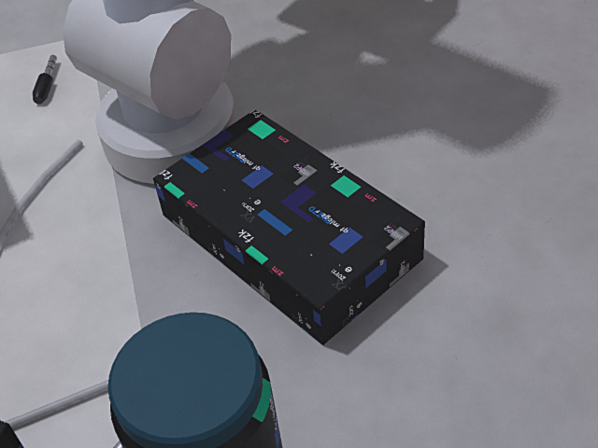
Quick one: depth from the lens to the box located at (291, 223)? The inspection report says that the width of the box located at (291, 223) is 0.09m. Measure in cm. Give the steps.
Real size = 9.0 cm (from the question)
Opposite edges: (239, 277), (334, 162)
Apparent size = √((334 − 239)² + (277 − 162)²) = 149 px
Focal length ≈ 910 px
Depth = focal length × real size ÷ apparent size = 910 × 9.0 ÷ 149 = 55.0 cm
